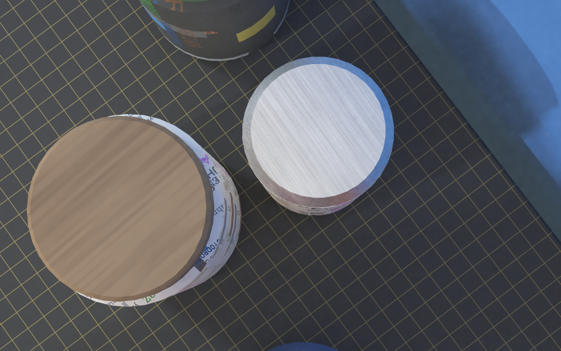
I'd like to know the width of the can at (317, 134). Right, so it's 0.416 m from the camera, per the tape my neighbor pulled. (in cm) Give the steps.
Depth = 41.6 cm (given)
Edge pixels: (259, 180), (375, 83)
Span in the image = sqrt((375 - 259)**2 + (180 - 83)**2) = 151 px
Focal length ~ 870 px
Actual span = depth * span in the image / focal length = 41.6 * 151 / 870 = 7.2 cm
